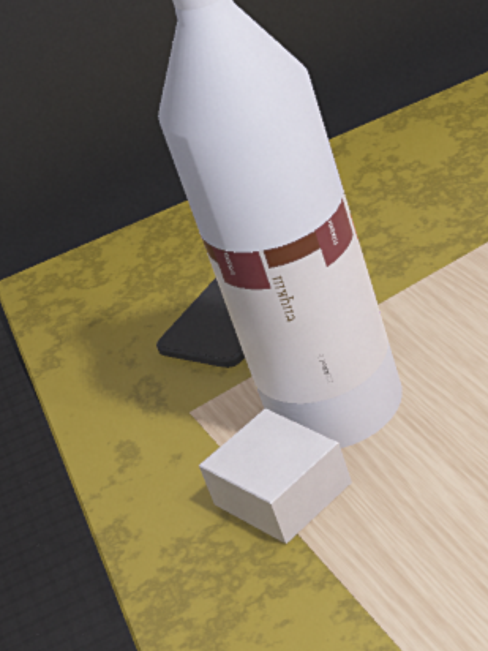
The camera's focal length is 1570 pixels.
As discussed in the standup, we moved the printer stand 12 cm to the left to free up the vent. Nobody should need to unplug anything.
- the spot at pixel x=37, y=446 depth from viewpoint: 209.9 cm.
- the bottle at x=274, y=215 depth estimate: 87.9 cm.
